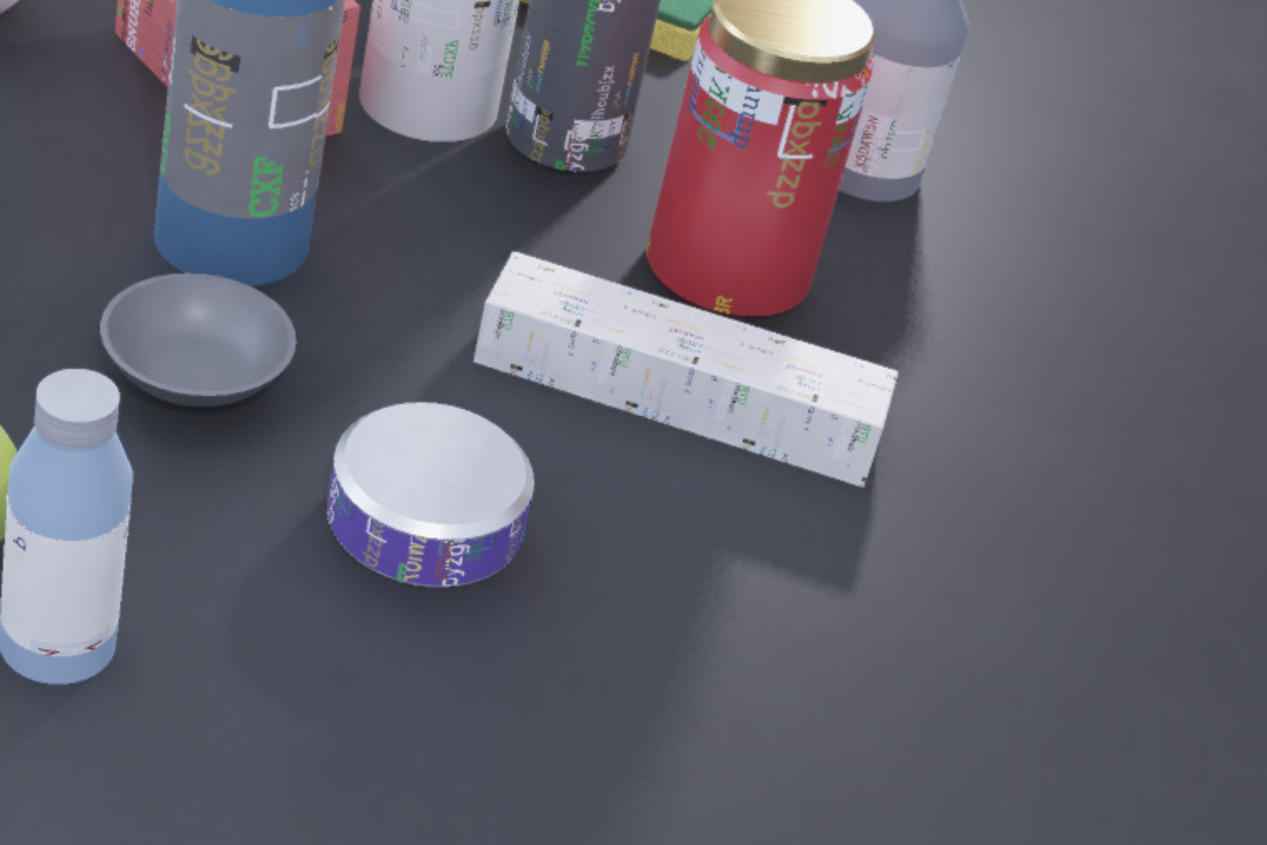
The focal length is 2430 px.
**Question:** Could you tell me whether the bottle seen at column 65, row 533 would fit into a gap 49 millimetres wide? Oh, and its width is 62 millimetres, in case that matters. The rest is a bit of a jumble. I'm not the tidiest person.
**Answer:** no

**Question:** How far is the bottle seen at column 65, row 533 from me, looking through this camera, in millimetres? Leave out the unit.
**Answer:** 1238

